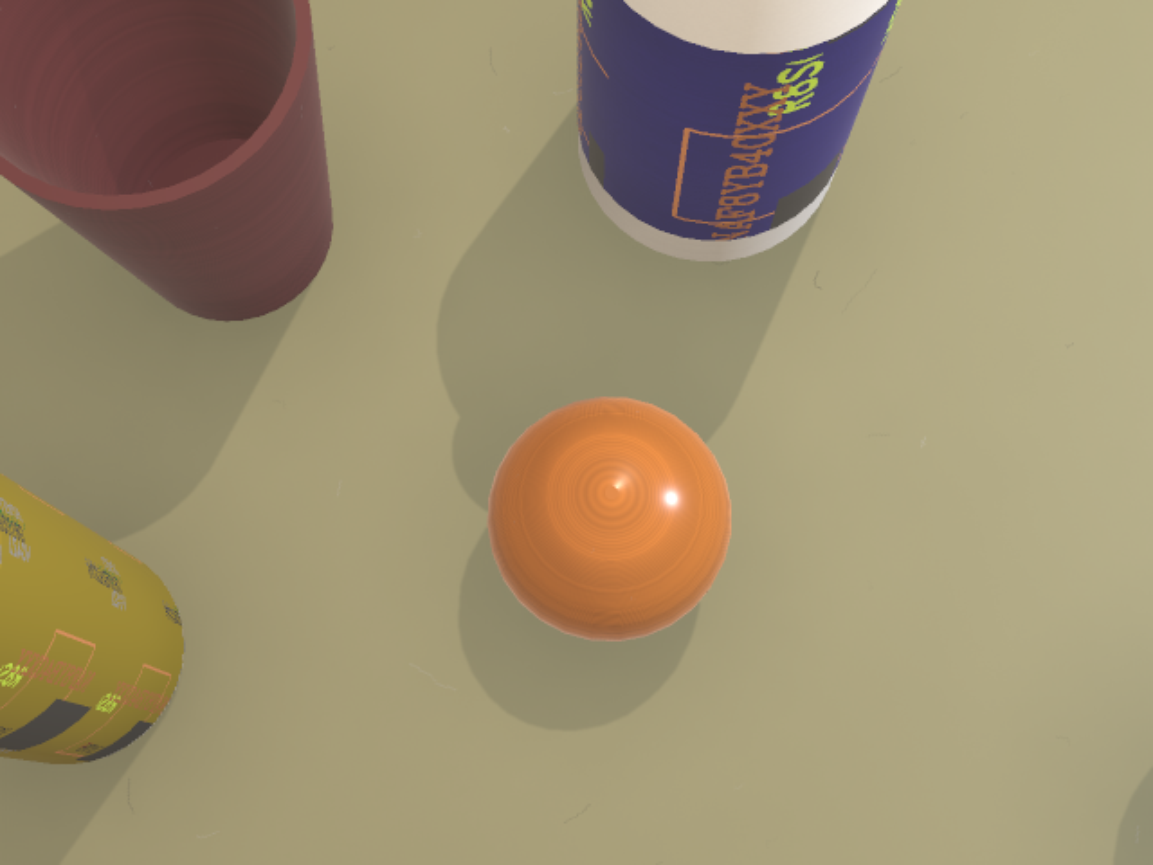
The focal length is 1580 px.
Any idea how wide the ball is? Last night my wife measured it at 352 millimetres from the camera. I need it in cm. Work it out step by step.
Depth = 35.2 cm (given)
Opposite edges: (502, 465), (716, 572)
Size in the image = sqrt((716 - 502)**2 + (572 - 465)**2) = 239 px
Actual size = depth * size in the image / focal length = 35.2 * 239 / 1580 = 5.3 cm
